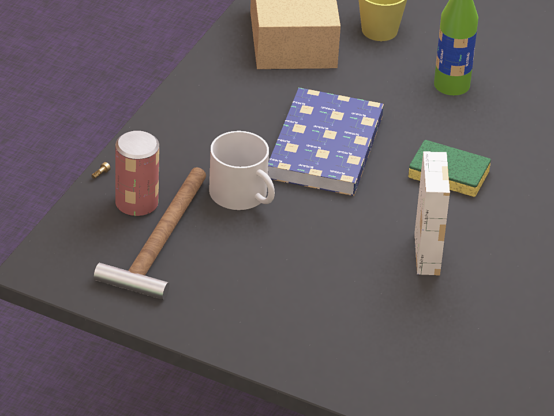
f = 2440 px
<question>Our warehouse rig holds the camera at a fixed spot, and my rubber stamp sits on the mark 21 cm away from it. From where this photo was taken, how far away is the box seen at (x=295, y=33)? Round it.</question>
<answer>399 cm</answer>
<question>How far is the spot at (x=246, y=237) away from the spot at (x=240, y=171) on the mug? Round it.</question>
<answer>10 cm</answer>
